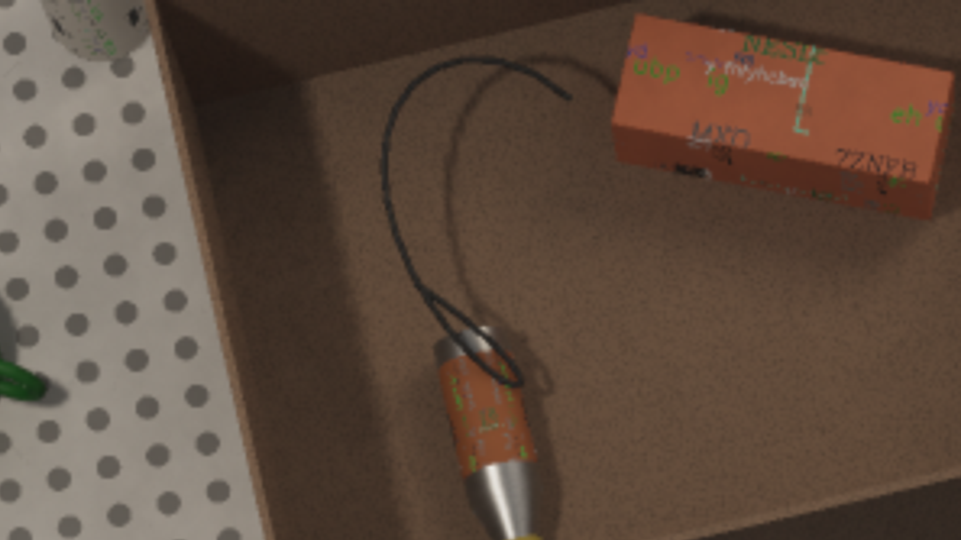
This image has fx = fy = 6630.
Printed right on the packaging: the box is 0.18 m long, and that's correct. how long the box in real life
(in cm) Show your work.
True size ≈ 18.0 cm (as stated)
No estimate is needed, so the answer is 18.0 cm.
